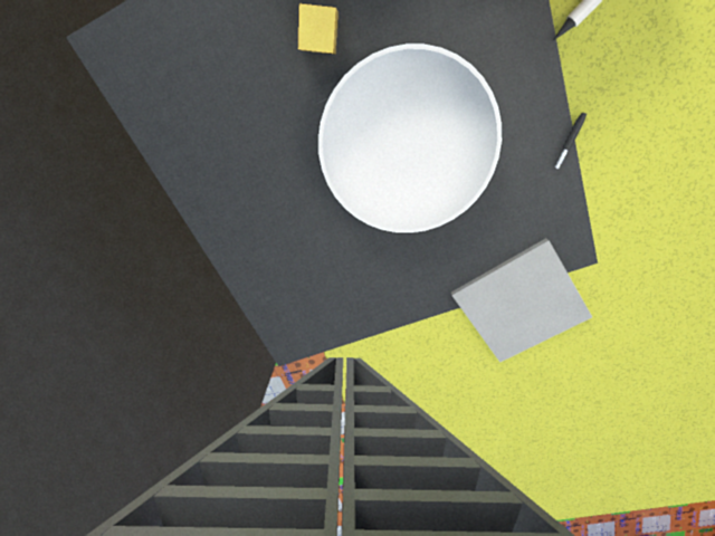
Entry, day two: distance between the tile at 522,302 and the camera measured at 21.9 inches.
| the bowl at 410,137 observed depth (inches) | 18.4 |
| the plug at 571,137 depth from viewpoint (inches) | 18 |
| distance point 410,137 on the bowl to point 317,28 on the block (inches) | 6 |
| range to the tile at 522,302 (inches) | 21.9 |
